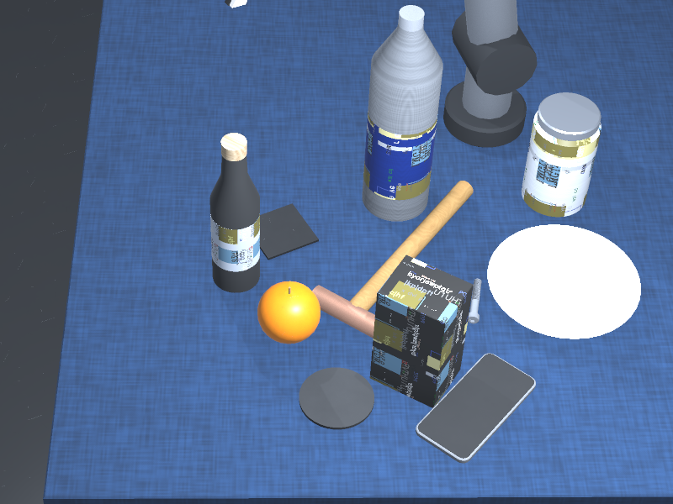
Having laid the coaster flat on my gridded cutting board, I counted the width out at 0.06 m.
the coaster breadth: 0.06 m
